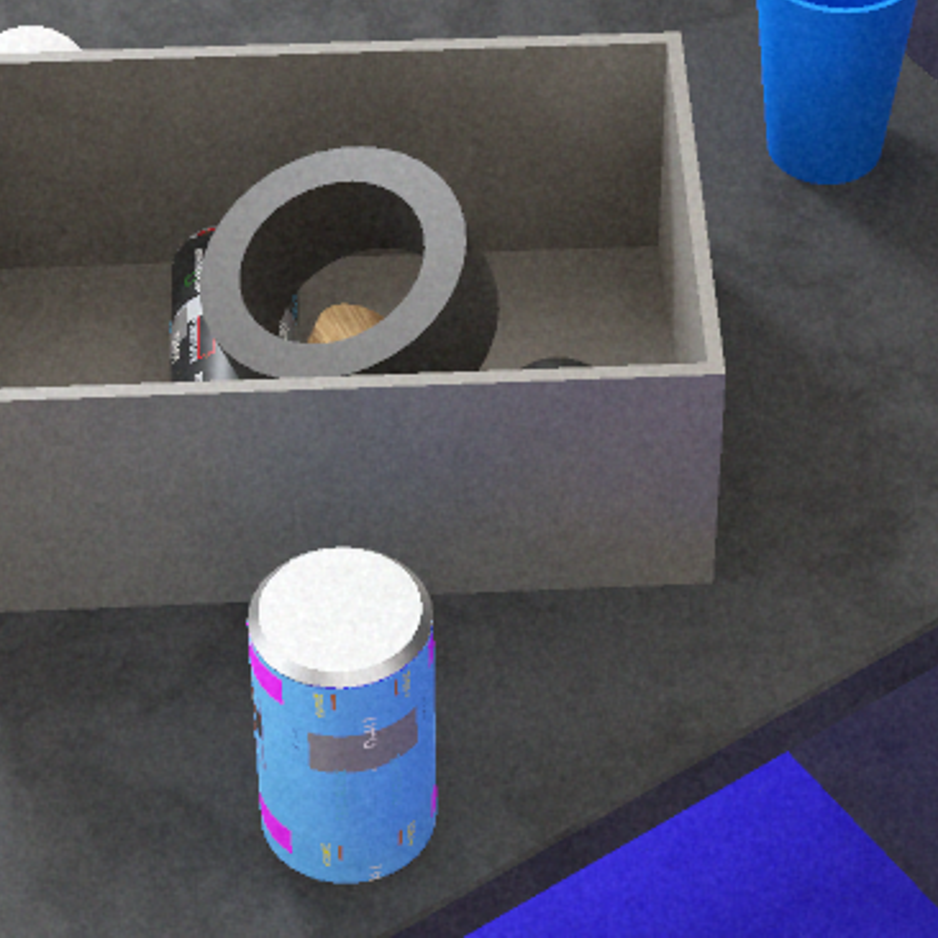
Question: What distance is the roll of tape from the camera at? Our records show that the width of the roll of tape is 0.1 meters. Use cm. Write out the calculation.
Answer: Physical span = 10.0 cm (your figure)
Edge pixels: (204, 267), (484, 256)
Span in the image = sqrt((484 - 204)**2 + (267 - 256)**2) = 280 px
Focal length ~ 3810 px
Distance from the camera = focal length * physical span / span in the image = 3810 * 10.0 / 280 = 136.1 cm
